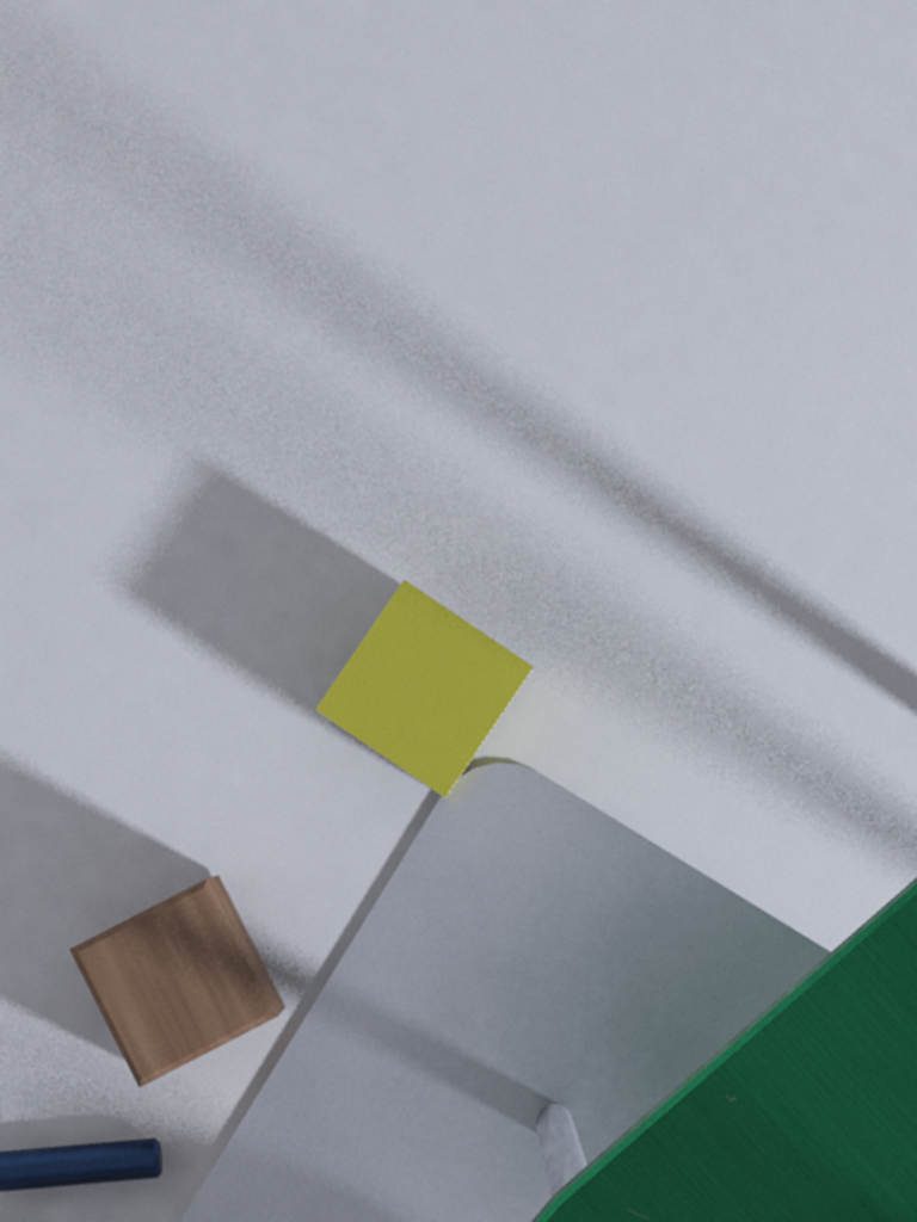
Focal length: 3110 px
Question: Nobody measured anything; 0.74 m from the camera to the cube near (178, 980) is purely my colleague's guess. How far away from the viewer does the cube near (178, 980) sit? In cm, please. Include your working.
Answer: True span ≈ 3.6 cm
Edge pixels: (103, 1018), (253, 942)
Span in pixels = √((253 − 103)² + (1018 − 942)²) = 168 px
Distance from the camera = focal length × true span / span in pixels = 3110 × 3.6 / 168 = 66.6 cm
